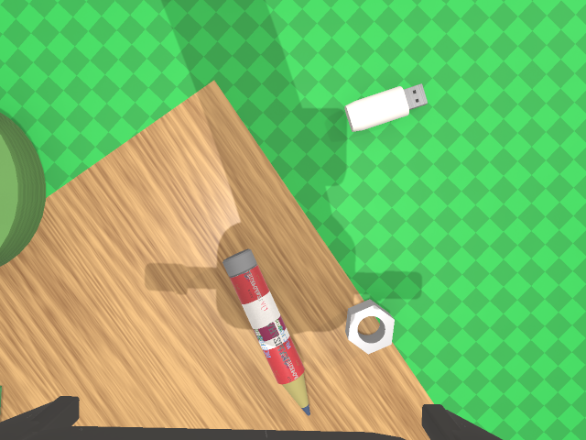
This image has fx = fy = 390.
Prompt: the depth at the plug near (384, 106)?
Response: 22.5 centimeters.

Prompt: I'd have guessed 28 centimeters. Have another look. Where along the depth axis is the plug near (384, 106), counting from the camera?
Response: 22.5 centimeters.

